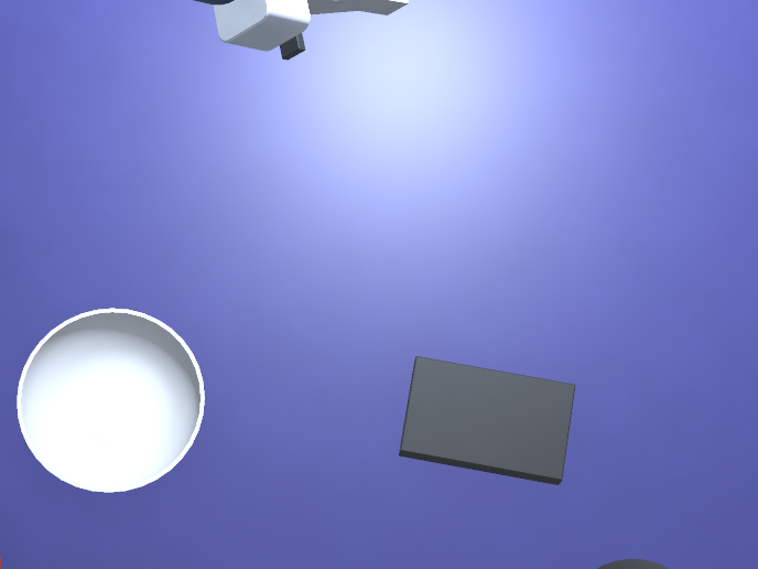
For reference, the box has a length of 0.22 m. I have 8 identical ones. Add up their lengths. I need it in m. 1.76
